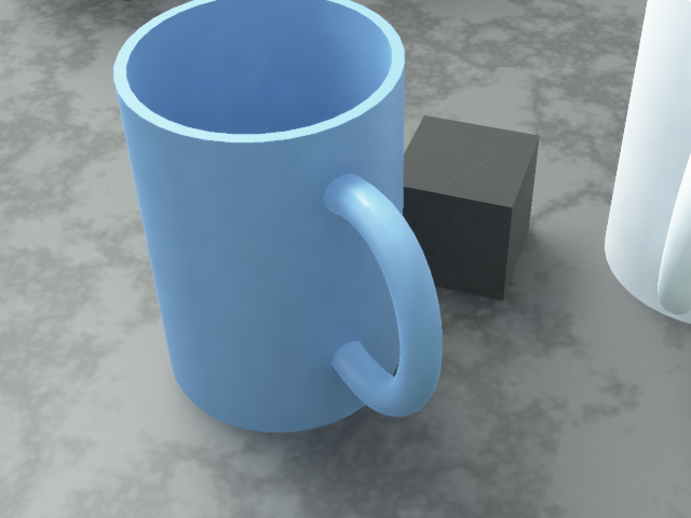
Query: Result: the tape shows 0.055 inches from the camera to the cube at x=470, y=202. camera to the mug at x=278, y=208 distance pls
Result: 9.6 inches
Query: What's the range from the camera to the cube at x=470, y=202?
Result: I think there's been a mix-up: it looks like 12.3 inches, not 0.055 inches.
